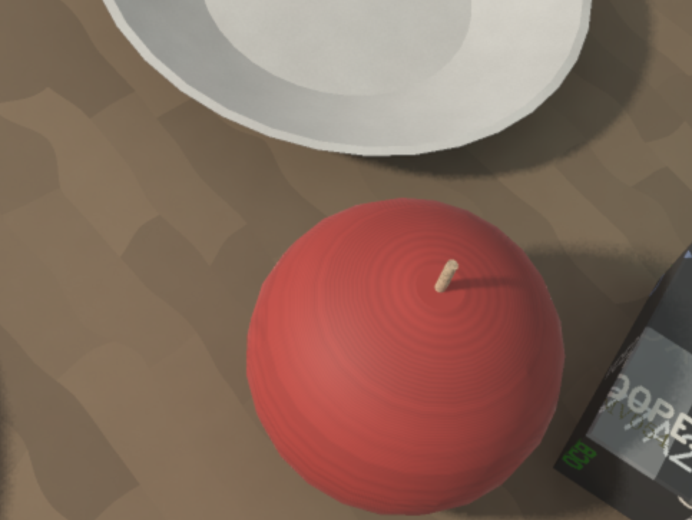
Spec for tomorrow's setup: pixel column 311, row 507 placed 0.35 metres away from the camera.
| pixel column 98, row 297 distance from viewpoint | 0.305 metres. |
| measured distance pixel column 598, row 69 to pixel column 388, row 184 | 0.093 metres. |
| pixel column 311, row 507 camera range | 0.287 metres. |
